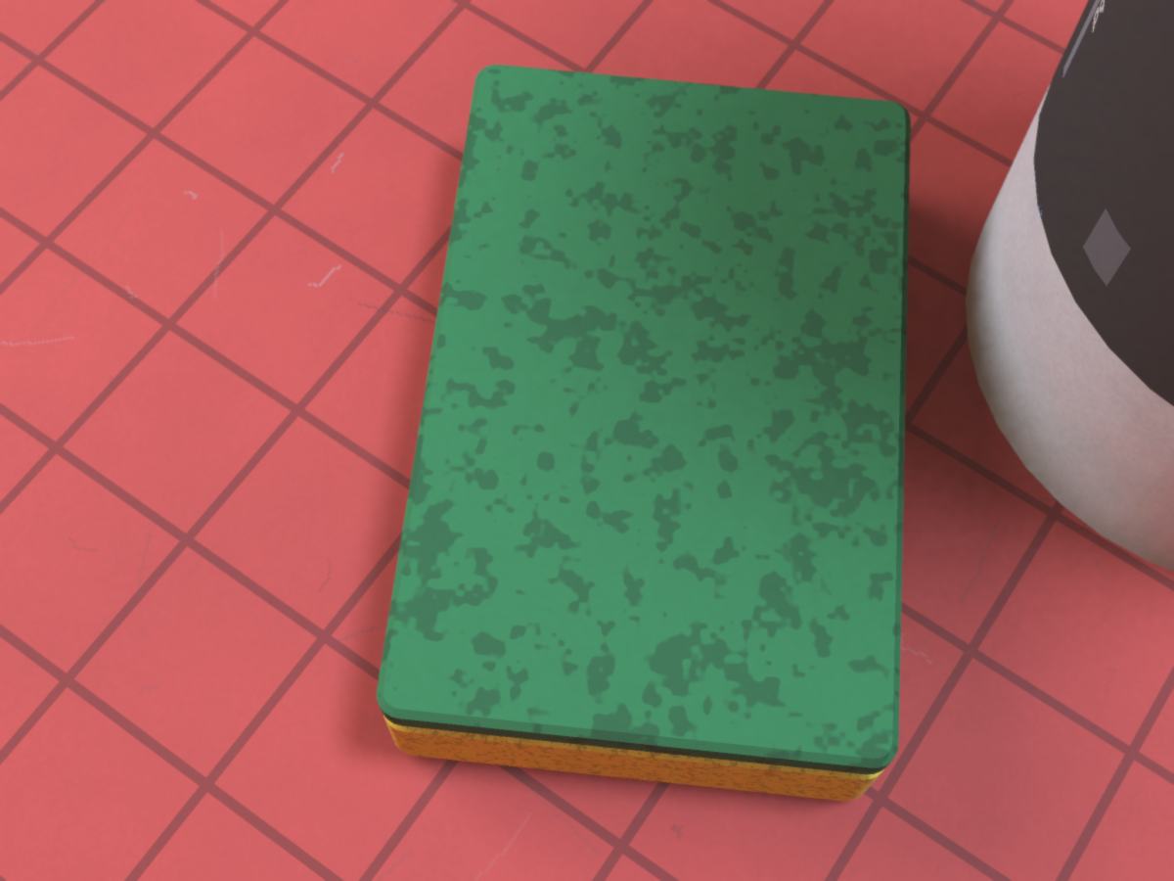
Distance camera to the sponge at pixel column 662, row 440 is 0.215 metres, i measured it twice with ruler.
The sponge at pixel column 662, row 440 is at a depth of 0.215 metres.
